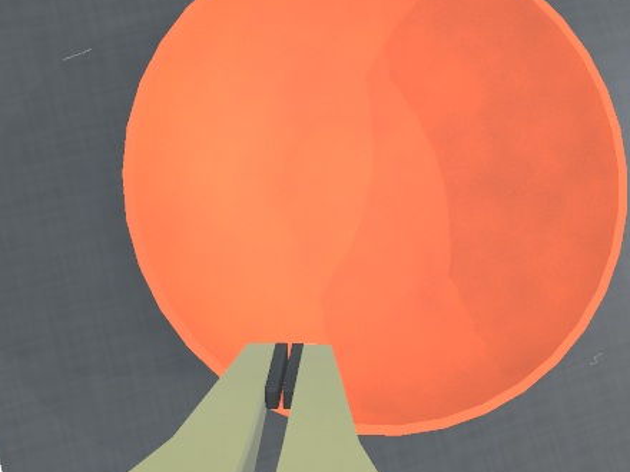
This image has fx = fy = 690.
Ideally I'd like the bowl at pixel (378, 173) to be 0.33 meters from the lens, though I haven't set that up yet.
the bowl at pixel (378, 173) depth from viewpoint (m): 0.258
